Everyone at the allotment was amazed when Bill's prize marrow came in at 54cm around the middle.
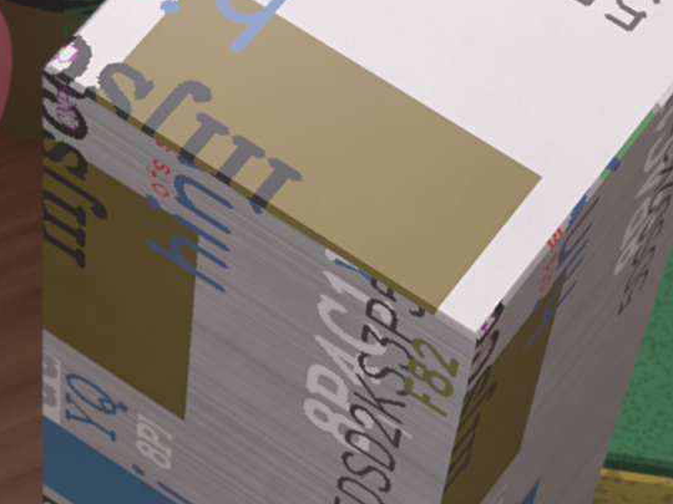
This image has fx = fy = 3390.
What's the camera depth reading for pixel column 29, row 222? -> 70cm
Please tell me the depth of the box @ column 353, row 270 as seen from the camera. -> 45cm
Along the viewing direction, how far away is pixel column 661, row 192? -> 51cm
